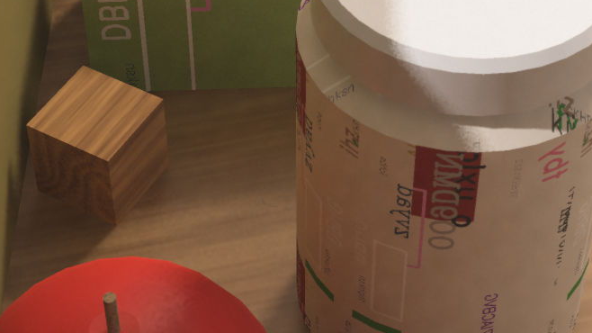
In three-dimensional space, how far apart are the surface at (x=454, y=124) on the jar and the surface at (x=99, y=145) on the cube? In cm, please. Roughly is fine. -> ~12 cm
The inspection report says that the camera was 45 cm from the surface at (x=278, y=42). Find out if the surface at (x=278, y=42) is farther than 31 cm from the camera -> yes
